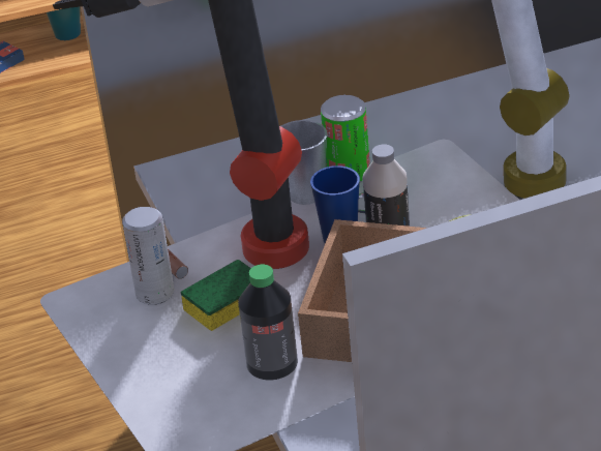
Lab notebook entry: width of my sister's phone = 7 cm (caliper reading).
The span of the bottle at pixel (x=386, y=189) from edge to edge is 6 cm.
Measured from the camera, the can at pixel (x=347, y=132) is 251 cm away.
